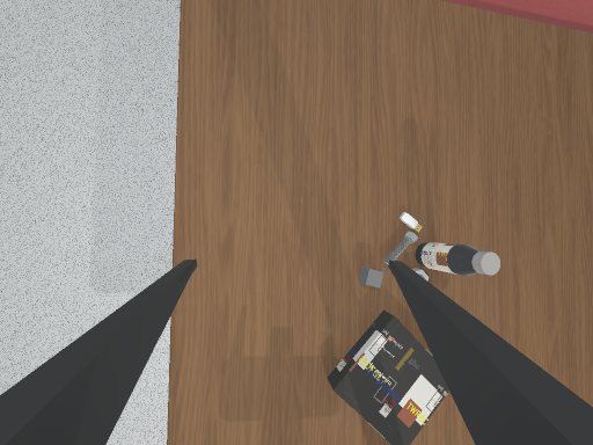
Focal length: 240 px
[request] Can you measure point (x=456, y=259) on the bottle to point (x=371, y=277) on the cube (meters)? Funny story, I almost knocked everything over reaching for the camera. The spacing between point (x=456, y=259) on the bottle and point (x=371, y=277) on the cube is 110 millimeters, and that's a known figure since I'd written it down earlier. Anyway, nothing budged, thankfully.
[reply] 0.11 m.
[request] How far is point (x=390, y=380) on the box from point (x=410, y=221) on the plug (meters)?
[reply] 0.231 m.
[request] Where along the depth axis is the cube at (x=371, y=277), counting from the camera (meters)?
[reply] 0.343 m.
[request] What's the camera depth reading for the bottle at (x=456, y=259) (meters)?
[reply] 0.307 m.
